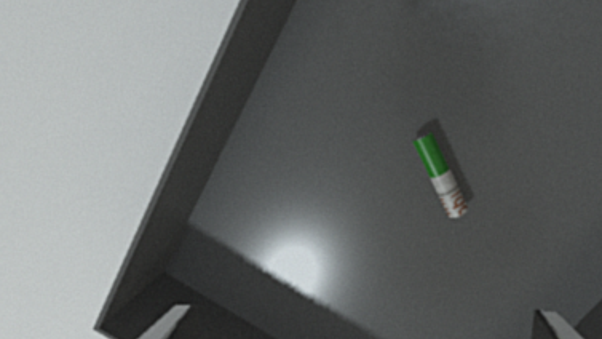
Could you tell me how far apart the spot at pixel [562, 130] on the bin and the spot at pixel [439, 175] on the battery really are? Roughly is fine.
Roughly 0.06 metres in a straight line.

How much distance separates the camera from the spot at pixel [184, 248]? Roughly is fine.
The depth is 0.28 metres.

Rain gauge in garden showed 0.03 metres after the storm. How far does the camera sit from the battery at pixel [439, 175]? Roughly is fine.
Close to 0.21 metres.

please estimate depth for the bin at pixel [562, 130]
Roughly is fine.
I'd say 0.2 metres.

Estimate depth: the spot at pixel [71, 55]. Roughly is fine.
The camera is 0.27 metres from the spot at pixel [71, 55].

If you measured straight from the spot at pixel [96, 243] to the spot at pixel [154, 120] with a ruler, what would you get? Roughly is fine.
It's about 0.09 metres.

